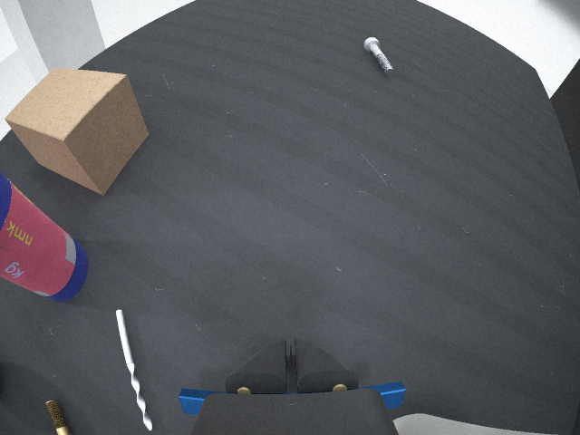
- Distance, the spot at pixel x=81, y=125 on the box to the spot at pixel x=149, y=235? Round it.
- Around 0.08 m.
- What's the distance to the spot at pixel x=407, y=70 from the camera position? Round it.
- Around 0.28 m.
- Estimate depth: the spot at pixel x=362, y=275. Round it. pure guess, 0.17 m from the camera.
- Around 0.16 m.
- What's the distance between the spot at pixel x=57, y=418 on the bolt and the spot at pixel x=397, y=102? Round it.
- Around 0.36 m.
